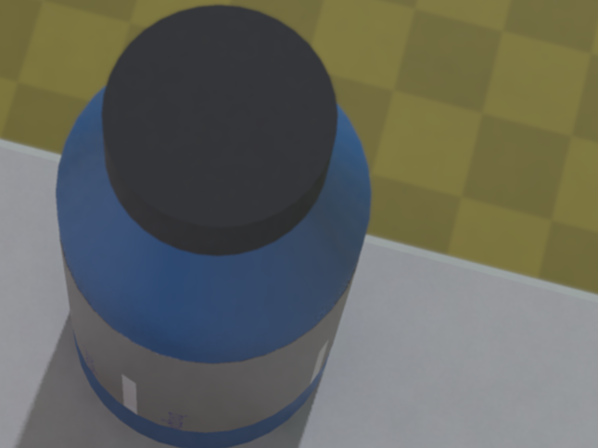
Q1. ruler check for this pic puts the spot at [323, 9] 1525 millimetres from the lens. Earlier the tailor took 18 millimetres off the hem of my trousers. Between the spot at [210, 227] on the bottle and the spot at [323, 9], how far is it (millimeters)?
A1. About 1169 millimetres

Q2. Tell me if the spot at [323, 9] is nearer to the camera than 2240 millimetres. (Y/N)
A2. Y

